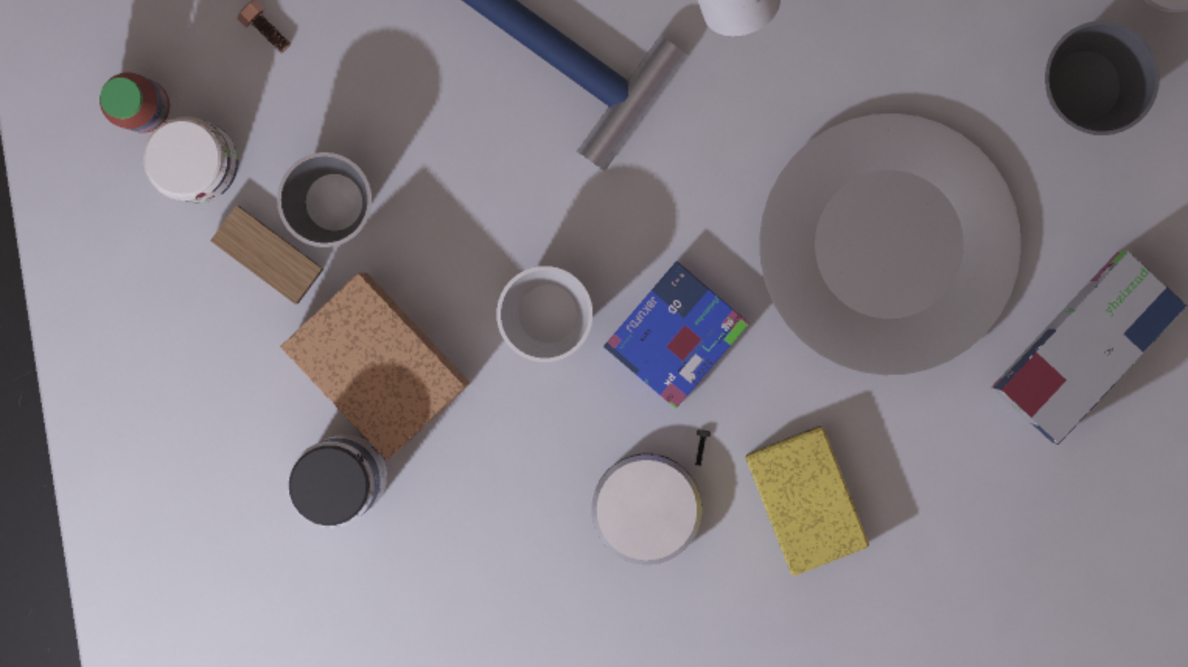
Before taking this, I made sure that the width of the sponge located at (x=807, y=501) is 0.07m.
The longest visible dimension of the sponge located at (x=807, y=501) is 0.11m.
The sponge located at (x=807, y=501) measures 0.07m across.
